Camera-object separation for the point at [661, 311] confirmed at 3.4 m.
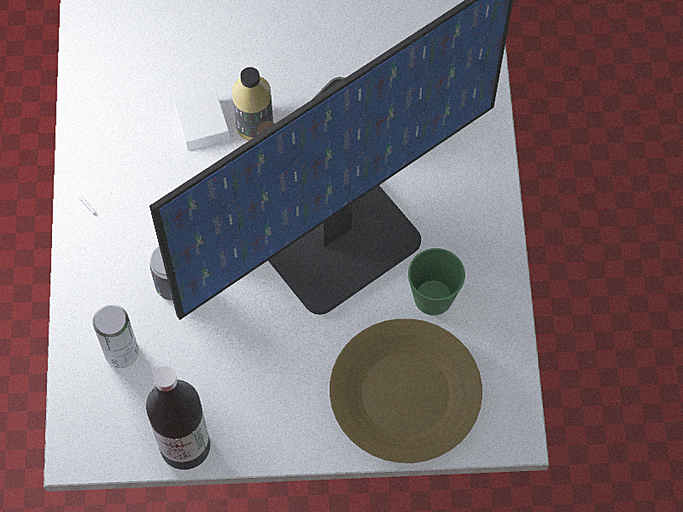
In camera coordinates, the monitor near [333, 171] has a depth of 2.2 m.
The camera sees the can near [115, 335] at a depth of 2.3 m.
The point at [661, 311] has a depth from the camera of 3.4 m.
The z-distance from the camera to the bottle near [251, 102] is 2.4 m.
